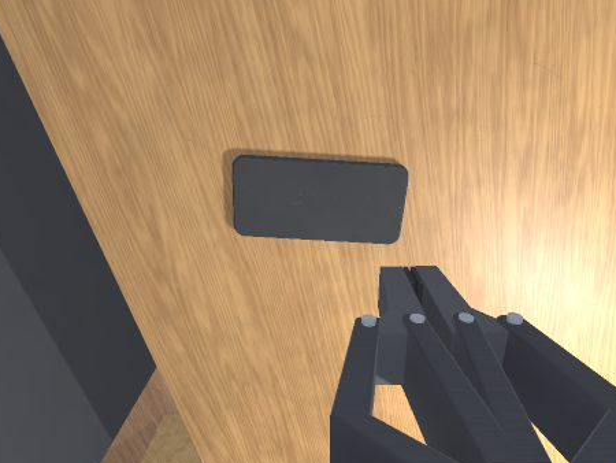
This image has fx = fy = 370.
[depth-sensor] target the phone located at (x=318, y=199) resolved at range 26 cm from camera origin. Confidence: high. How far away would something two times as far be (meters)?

0.52

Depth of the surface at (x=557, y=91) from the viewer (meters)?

0.236

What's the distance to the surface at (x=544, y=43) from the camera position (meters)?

0.226

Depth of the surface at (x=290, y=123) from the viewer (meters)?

0.249

